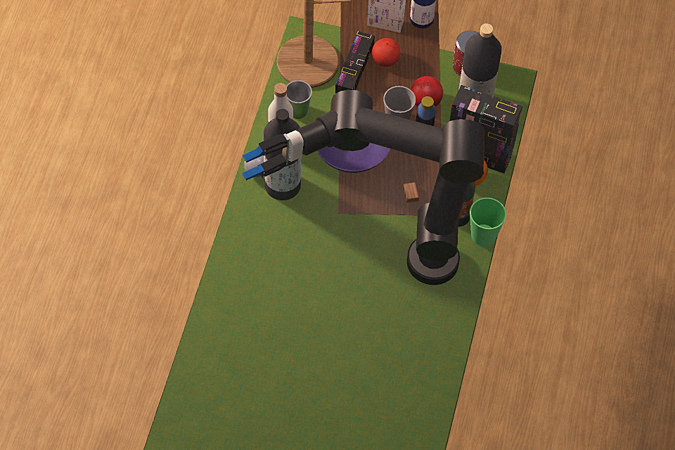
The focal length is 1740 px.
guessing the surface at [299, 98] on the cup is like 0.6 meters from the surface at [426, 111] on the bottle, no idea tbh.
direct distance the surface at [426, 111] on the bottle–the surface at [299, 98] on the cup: 0.3 meters
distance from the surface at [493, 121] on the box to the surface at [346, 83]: 0.4 meters
